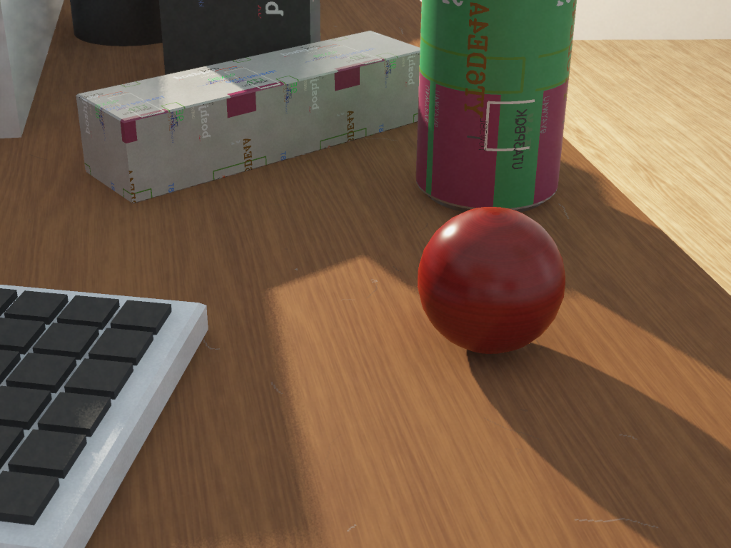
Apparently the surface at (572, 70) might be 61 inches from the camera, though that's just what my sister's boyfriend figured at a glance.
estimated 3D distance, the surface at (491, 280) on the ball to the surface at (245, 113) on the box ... 8 inches
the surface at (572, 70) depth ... 130 inches
